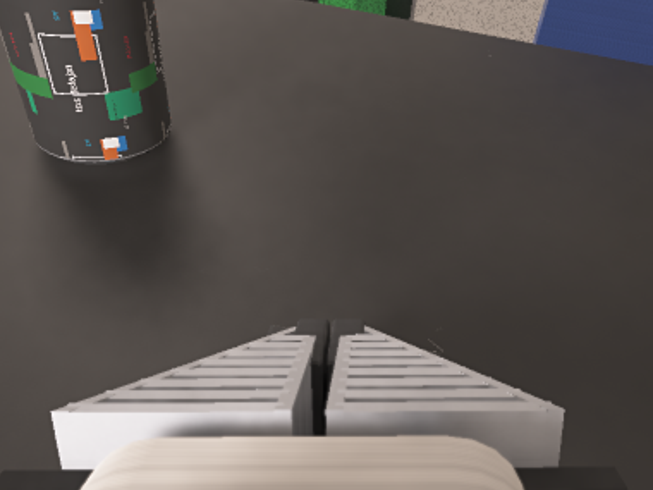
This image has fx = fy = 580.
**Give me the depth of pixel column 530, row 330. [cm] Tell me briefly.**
Depth: 25.4 centimeters.

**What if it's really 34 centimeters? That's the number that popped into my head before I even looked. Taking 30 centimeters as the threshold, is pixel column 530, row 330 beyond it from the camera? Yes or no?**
No.

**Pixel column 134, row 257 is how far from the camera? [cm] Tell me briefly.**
About 27.9 centimeters.

